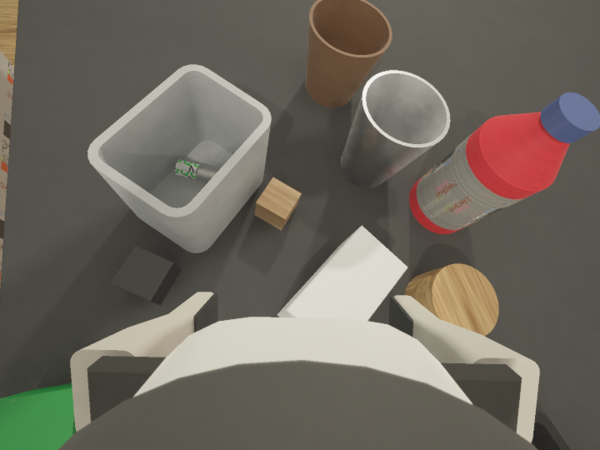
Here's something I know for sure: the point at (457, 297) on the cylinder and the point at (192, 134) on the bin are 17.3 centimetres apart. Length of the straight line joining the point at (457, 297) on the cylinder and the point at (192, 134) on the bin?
17.3 centimetres
